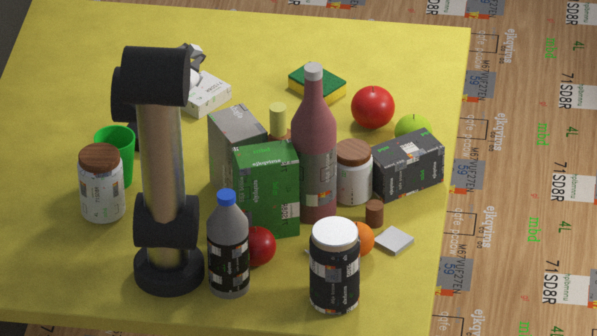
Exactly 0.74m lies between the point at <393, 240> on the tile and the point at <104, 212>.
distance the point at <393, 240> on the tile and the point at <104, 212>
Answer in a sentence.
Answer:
From the point at <393, 240> on the tile to the point at <104, 212> it is 0.74m.
